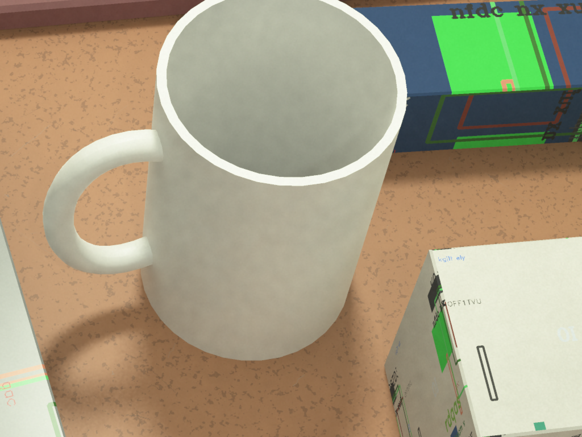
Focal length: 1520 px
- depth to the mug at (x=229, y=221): 470 mm
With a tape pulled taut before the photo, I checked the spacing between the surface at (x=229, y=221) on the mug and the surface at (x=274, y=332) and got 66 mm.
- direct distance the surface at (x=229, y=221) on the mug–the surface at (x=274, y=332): 66 mm
